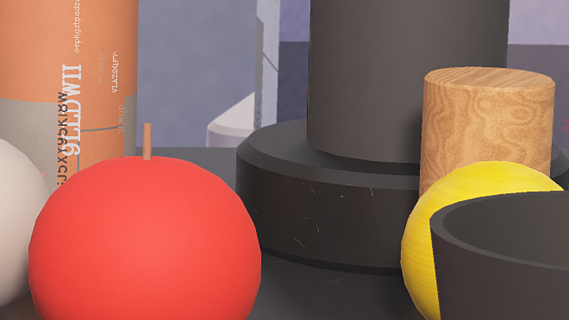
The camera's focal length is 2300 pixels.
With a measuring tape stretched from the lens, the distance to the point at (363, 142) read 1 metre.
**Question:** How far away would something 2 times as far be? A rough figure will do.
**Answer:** 2 metres

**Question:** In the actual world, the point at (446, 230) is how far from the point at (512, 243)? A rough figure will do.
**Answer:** 0.05 metres

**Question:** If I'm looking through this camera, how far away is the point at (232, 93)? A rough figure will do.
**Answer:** 4.24 metres

